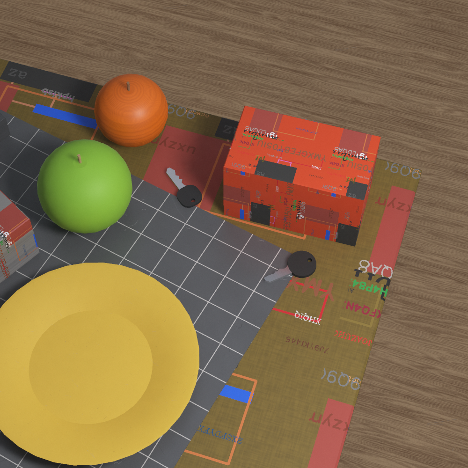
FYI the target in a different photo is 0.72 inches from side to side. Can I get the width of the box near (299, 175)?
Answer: about 4.8 inches
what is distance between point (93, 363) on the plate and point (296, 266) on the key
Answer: about 7.6 inches
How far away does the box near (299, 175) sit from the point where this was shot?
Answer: about 37.5 inches
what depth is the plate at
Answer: about 37.2 inches
